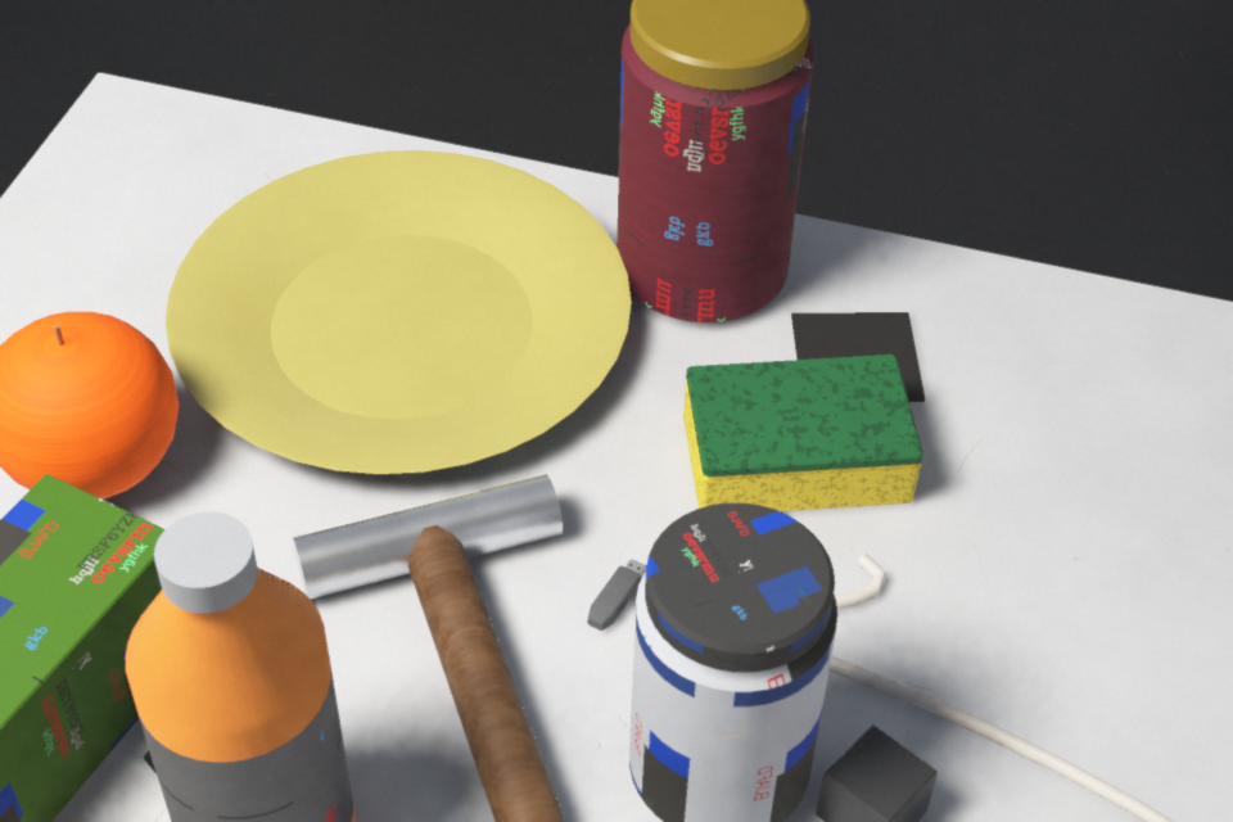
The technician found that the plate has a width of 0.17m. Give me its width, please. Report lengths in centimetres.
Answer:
17 cm.
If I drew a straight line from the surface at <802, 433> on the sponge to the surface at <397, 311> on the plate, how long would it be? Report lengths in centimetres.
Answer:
16.8 cm.
